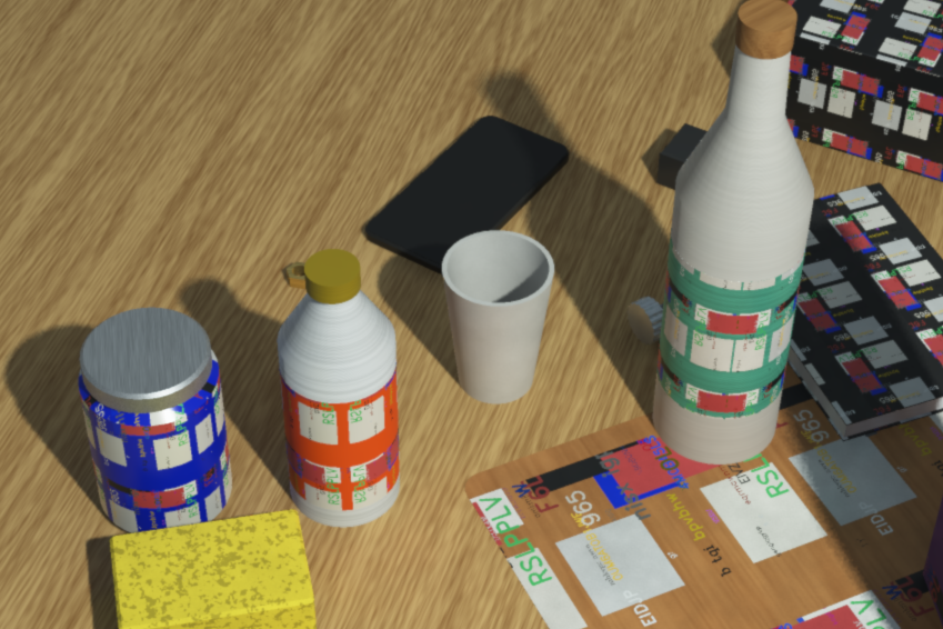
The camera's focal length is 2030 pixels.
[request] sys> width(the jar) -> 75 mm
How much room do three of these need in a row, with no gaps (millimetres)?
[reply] 225 mm
